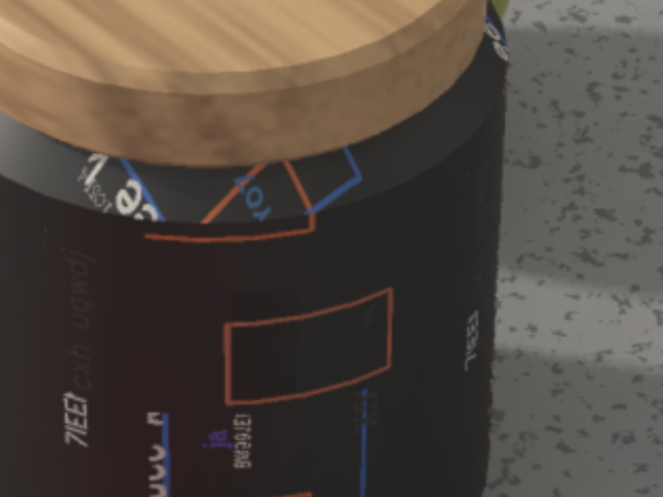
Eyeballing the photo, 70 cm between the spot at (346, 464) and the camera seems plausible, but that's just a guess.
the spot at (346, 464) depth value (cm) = 53
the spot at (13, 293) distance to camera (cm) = 51.8
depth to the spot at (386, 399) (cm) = 52.7
